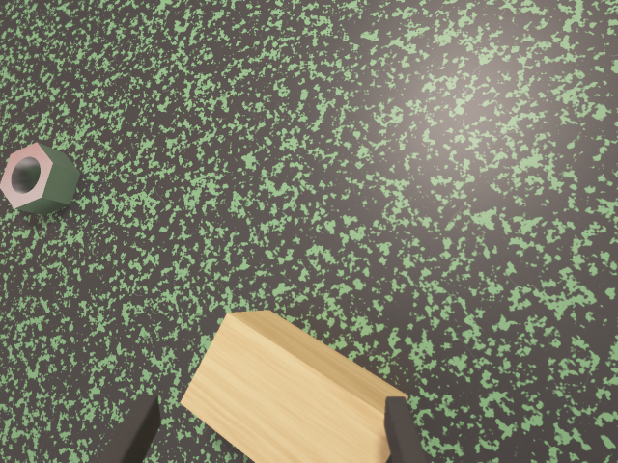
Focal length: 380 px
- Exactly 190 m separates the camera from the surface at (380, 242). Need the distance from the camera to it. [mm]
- 190 m can't be right. It looks like about 191 millimeters.
